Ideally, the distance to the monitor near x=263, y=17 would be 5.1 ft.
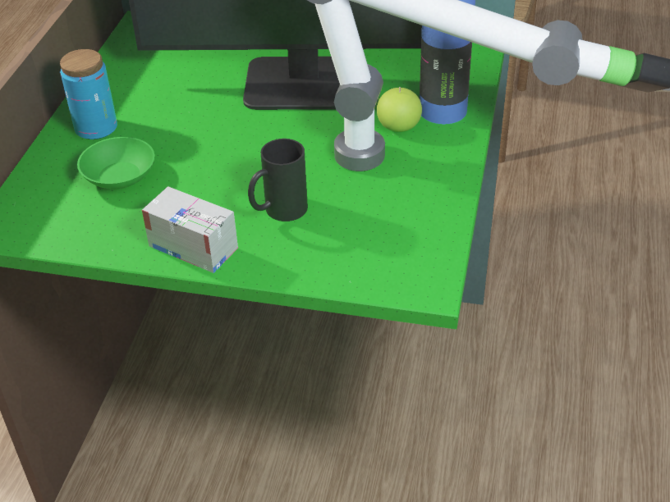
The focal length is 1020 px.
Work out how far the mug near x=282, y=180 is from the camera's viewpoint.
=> Looks like 5.2 ft.
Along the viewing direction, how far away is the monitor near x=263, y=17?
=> Maybe 6 ft.
